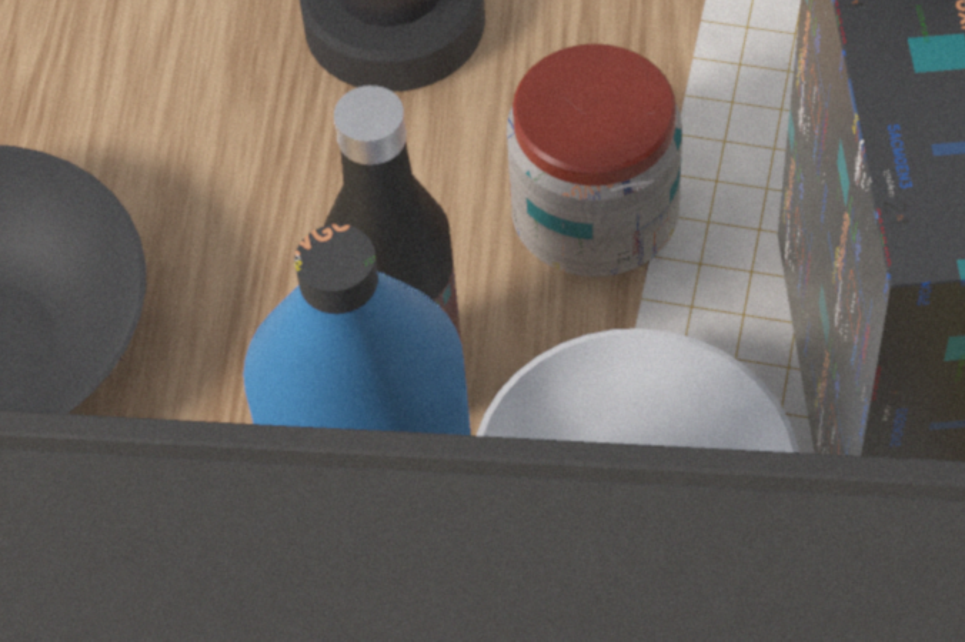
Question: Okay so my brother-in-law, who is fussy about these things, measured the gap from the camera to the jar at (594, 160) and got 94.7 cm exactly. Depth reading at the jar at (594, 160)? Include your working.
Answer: Distance = 94.7 cm (as stated)
No estimate is needed, so the answer is 94.7 cm.
